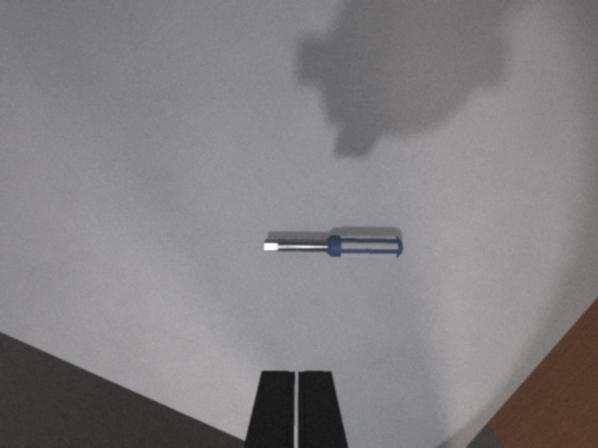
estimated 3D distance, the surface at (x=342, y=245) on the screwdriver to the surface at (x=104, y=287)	19.7 cm
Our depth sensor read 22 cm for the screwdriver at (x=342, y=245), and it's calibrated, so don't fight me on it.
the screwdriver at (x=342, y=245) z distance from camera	22 cm
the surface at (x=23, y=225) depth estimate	23.8 cm
